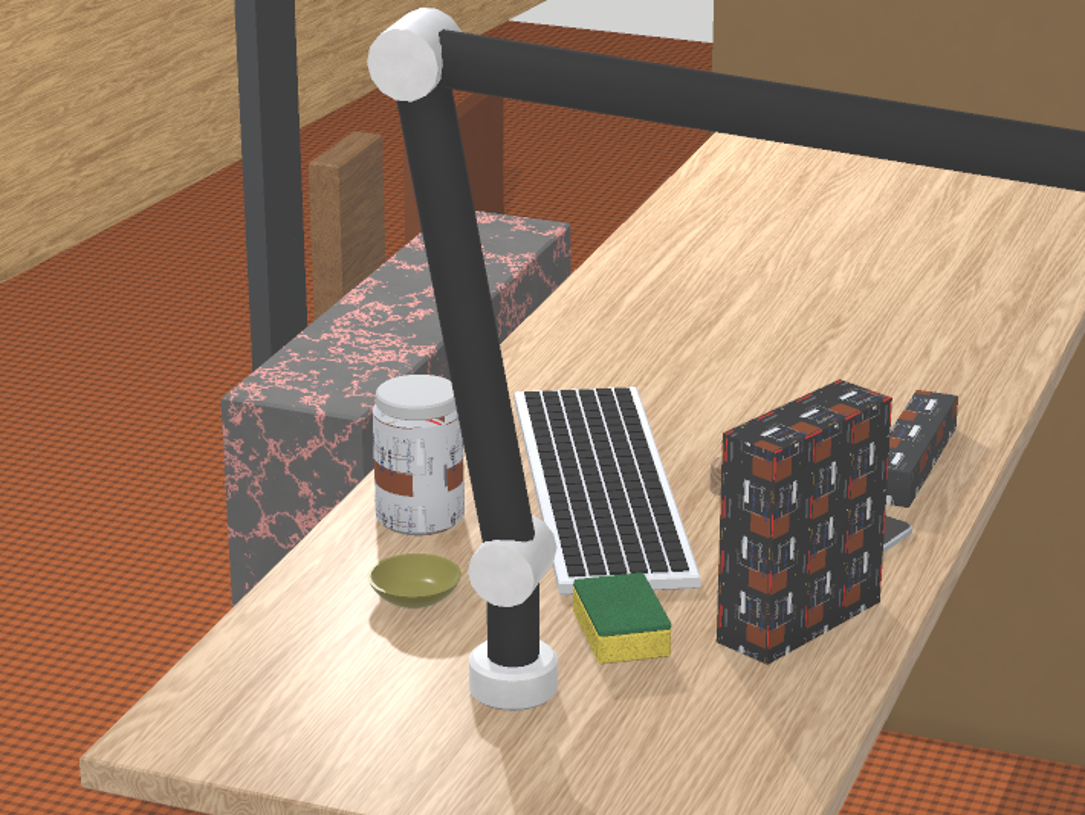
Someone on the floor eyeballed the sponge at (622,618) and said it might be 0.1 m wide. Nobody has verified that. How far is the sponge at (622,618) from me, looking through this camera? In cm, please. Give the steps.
Physical size ≈ 7.7 cm
Edge pixels: (579, 622), (666, 613)
Size in pixels = √((666 − 579)² + (622 − 613)²) = 87 px
Focal length ≈ 2720 px
Depth = focal length × physical size ÷ size in pixels = 2720 × 7.7 ÷ 87 = 240.7 cm
